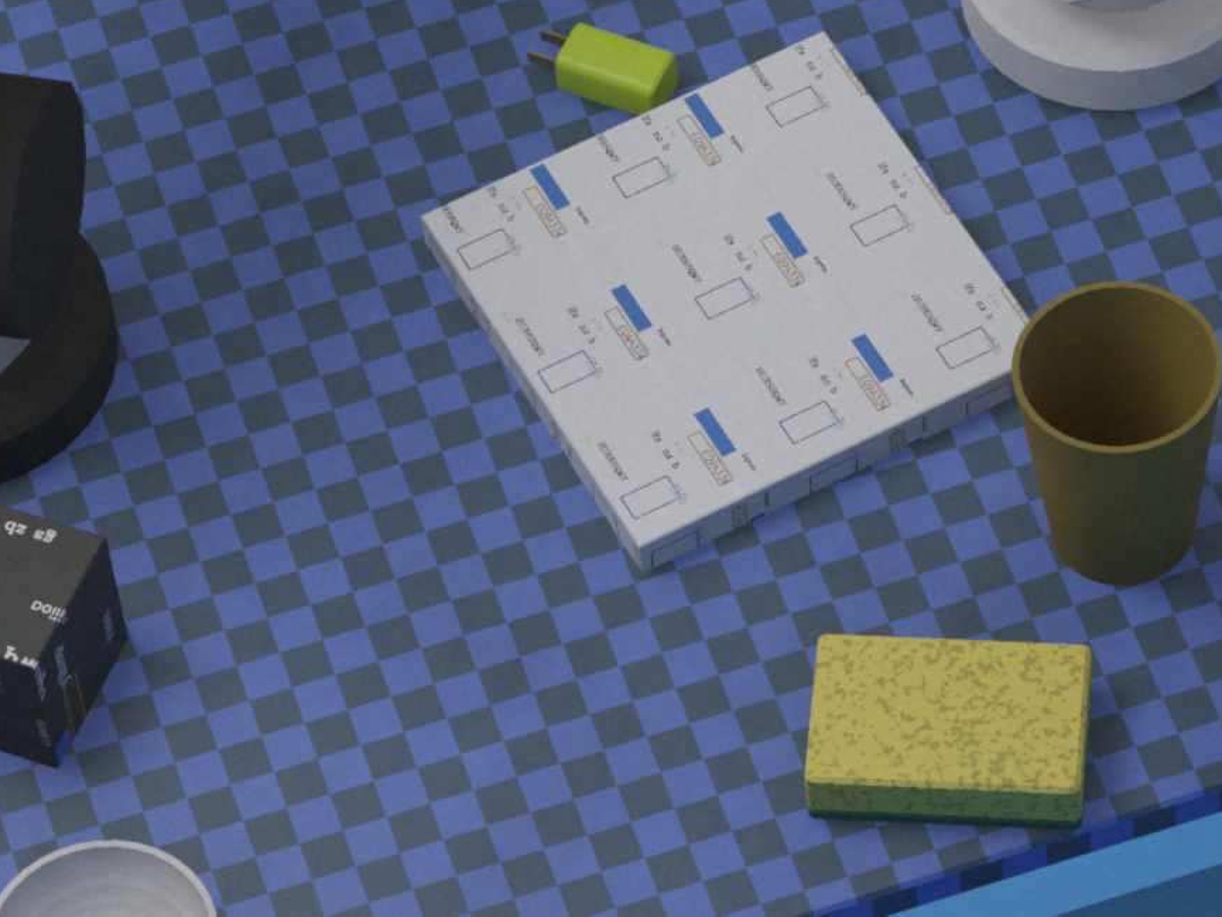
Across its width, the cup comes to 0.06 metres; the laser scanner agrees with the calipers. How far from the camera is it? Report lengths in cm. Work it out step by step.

Physical size ≈ 6.0 cm (as stated)
Edges: (1022, 415), (1208, 449)
Apparent size = √((1208 − 1022)² + (449 − 415)²) = 189 px
Focal length ≈ 7640 px
Depth = focal length × physical size ÷ apparent size = 7640 × 6.0 ÷ 189 = 242.5 cm
